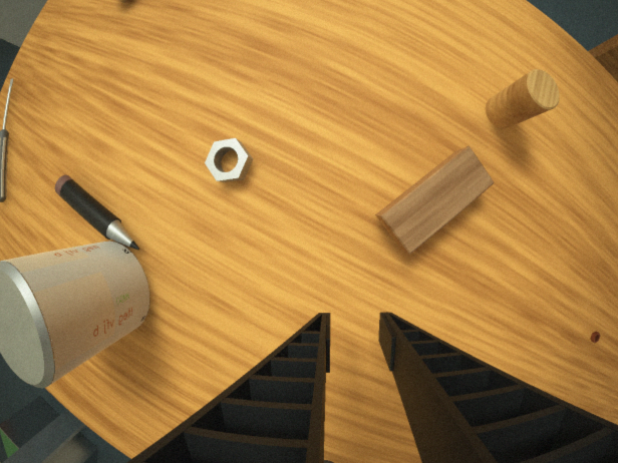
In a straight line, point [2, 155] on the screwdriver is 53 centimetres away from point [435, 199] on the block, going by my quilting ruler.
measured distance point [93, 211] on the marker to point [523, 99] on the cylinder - 37.8 centimetres.
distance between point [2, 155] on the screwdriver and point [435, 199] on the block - 53 centimetres.
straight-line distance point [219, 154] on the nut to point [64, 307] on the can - 16.9 centimetres.
